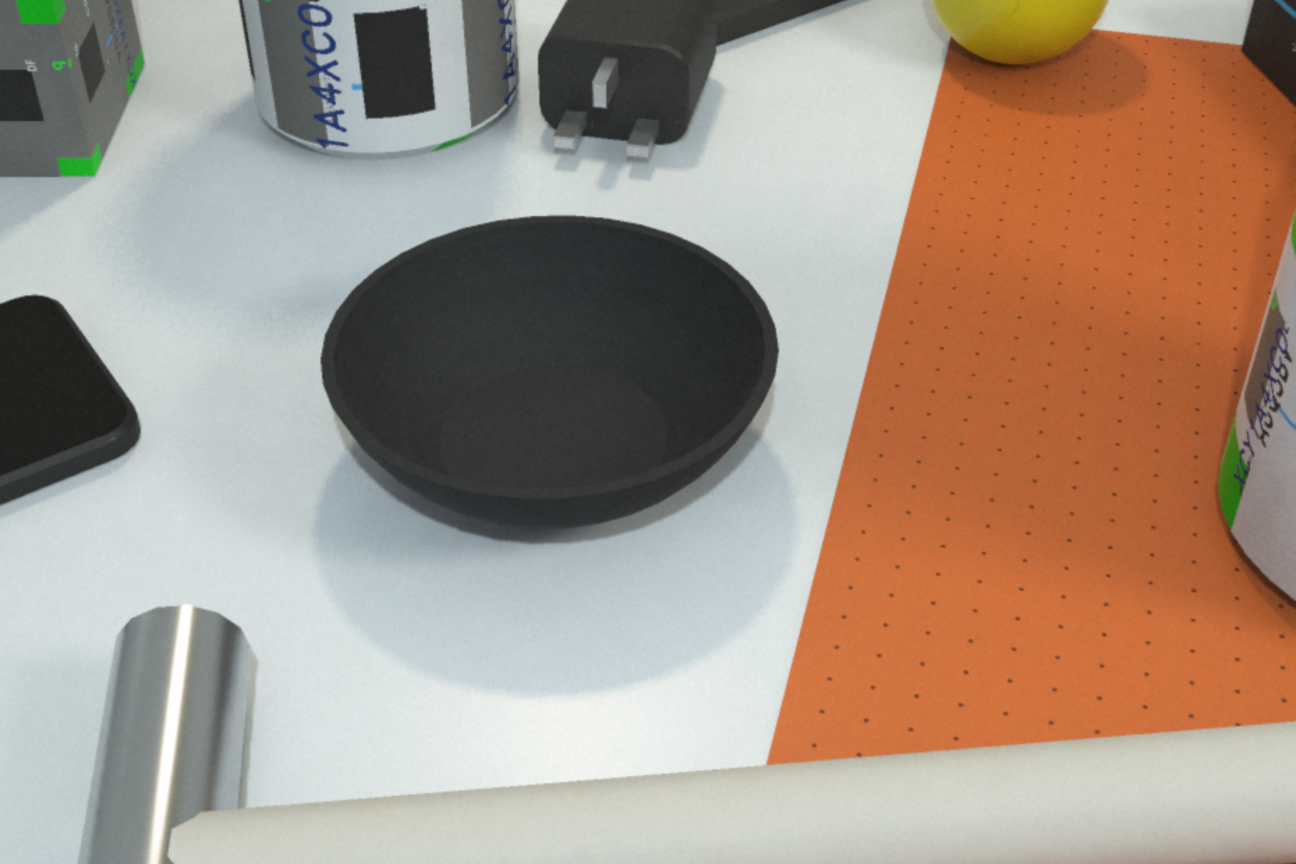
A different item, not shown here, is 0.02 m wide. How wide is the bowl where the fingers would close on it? 0.1 m.
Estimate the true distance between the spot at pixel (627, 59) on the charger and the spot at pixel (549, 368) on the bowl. 0.117 m.
